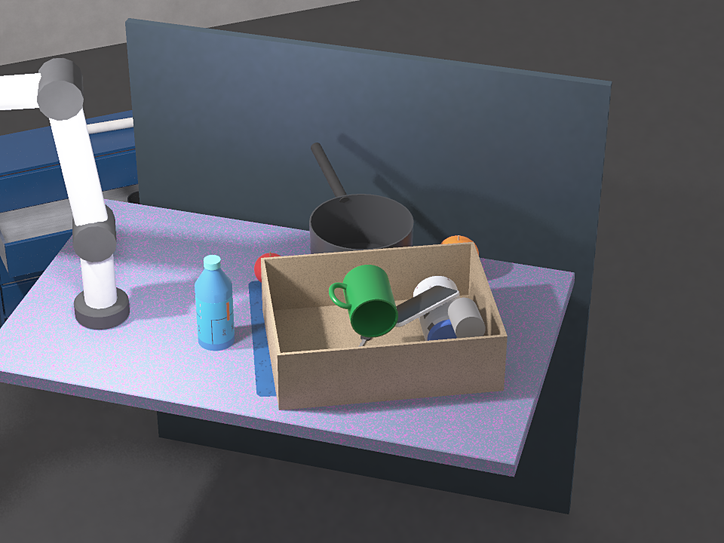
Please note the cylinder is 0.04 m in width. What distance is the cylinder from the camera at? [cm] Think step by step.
Real size = 4.0 cm, as given
Edges: (451, 324), (479, 313)
Apparent size = sqrt((479 - 451)^2 + (324 - 313)^2) = 30 px
Focal length ≈ 1710 px
Distance = focal length * real size / apparent size = 1710 * 4.0 / 30 = 228.0 cm
